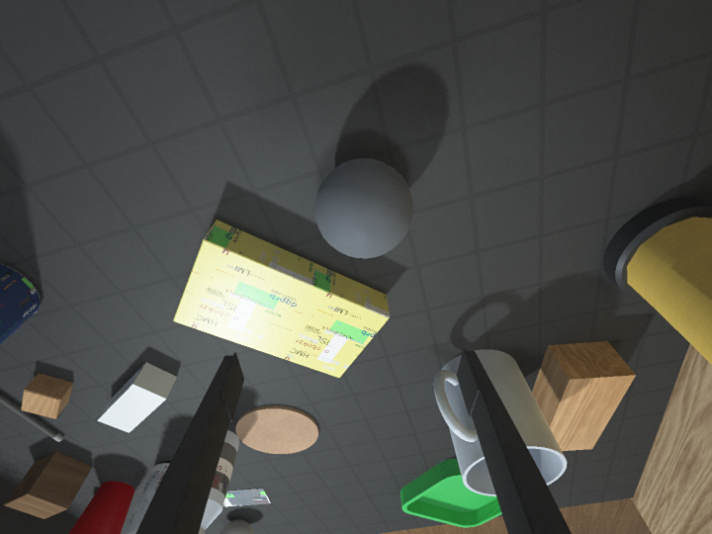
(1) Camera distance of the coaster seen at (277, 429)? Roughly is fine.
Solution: 0.44 meters
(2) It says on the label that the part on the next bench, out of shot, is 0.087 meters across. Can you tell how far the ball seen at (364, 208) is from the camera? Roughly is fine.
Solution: 0.2 meters
